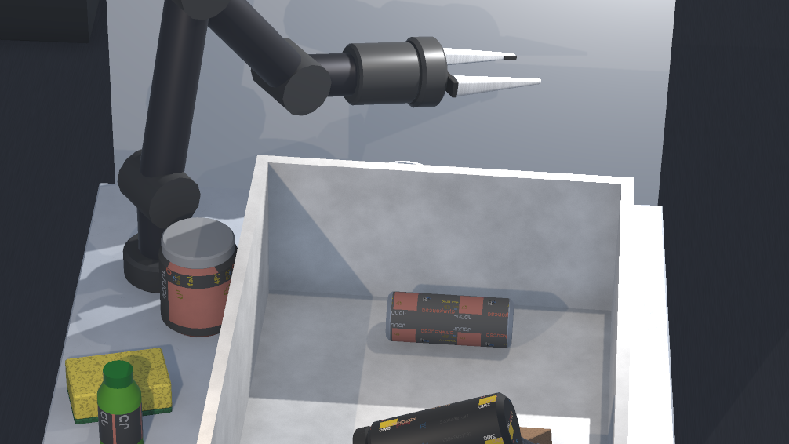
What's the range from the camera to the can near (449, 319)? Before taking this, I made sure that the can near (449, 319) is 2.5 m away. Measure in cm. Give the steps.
Distance ≈ 250.0 cm (from the question)
No estimate is needed, so the answer is 250.0 cm.
